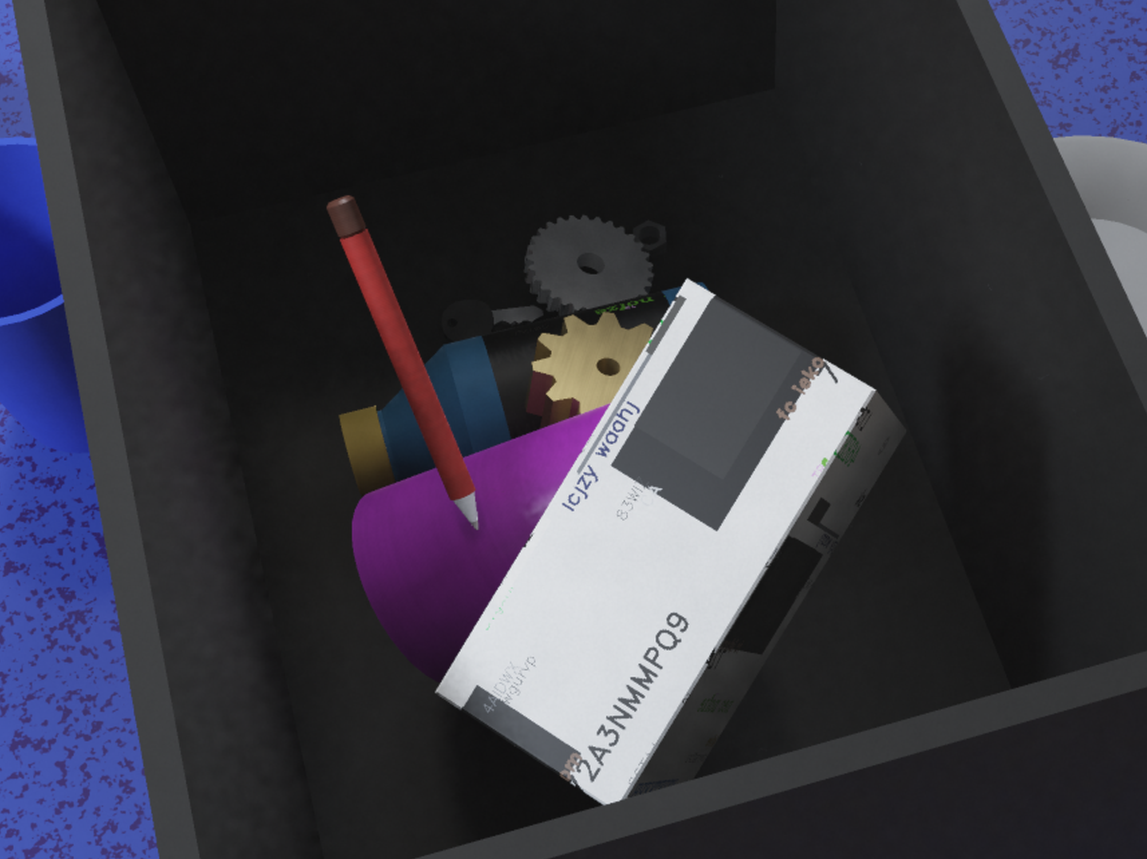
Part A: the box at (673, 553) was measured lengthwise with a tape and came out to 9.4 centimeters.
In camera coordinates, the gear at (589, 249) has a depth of 54.9 centimeters.
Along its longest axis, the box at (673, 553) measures 9.4 centimeters.
